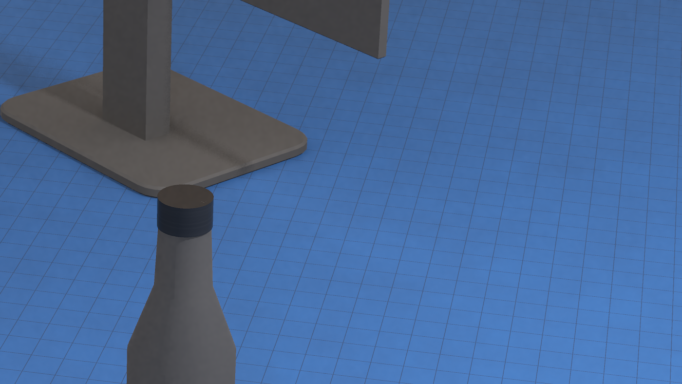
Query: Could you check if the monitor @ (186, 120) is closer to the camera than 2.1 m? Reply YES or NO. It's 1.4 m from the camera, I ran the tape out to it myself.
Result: YES
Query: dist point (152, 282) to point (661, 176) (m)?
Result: 0.35 m
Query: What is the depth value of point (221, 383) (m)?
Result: 0.93 m
